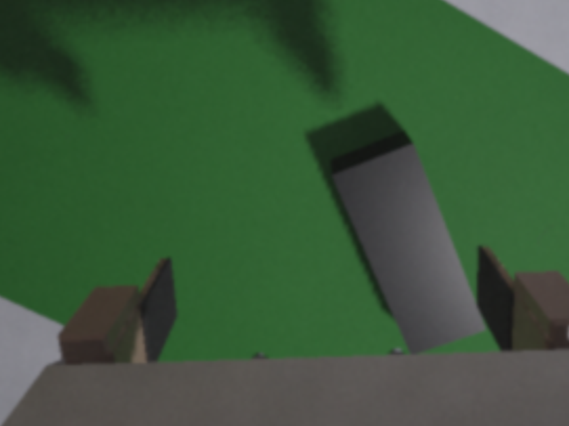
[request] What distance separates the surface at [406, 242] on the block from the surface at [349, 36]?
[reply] approximately 106 millimetres
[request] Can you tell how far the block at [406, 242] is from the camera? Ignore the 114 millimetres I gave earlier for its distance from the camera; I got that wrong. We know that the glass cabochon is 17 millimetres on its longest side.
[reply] approximately 251 millimetres
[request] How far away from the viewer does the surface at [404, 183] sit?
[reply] approximately 238 millimetres
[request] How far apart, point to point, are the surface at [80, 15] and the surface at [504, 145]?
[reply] approximately 224 millimetres
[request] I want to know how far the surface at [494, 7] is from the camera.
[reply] approximately 220 millimetres
